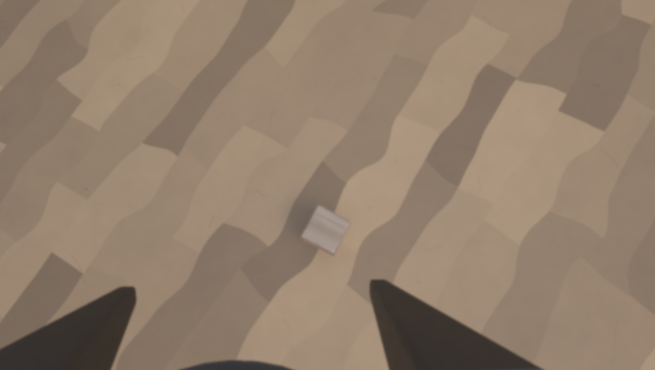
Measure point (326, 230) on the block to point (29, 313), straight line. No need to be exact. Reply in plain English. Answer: Somewhere around 16 cm.
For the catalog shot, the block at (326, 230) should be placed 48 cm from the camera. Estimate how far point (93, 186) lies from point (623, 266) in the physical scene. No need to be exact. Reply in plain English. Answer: Approximately 27 cm.
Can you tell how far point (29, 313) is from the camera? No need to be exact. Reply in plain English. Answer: Roughly 26 cm.
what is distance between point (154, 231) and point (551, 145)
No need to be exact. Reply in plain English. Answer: It comes to 21 cm.
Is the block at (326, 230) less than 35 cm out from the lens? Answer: yep
